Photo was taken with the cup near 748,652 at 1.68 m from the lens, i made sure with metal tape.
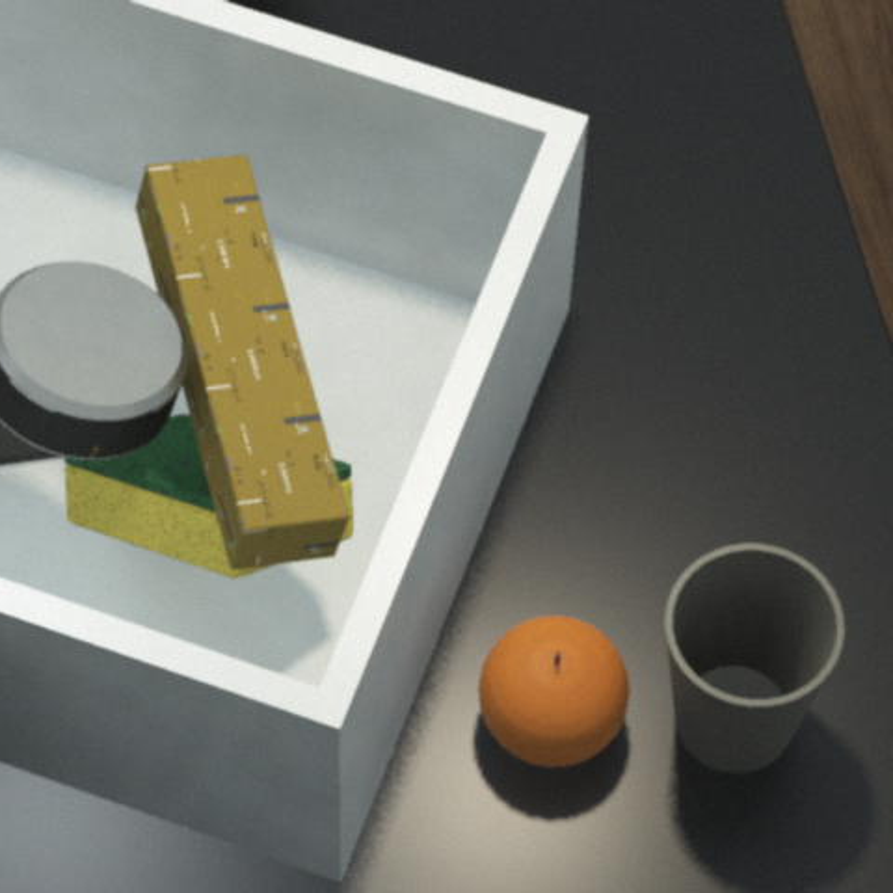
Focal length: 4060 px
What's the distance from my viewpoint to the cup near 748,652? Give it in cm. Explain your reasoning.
Distance = 168.0 cm (from the question)
There's nothing to calculate: the depth is 168.0 cm.
